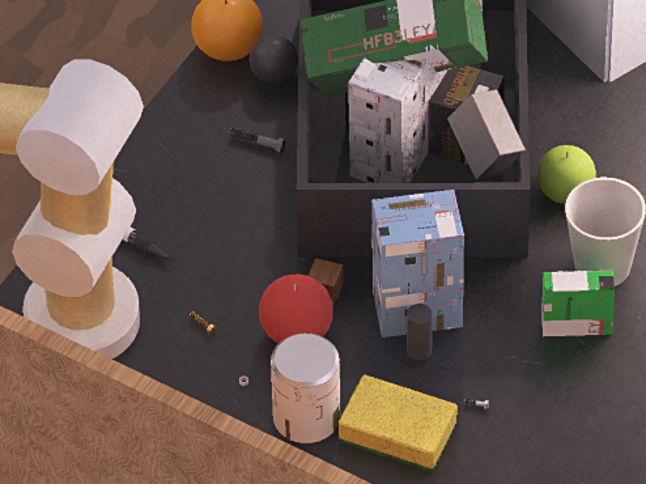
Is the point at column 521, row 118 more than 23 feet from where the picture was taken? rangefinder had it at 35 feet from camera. yep
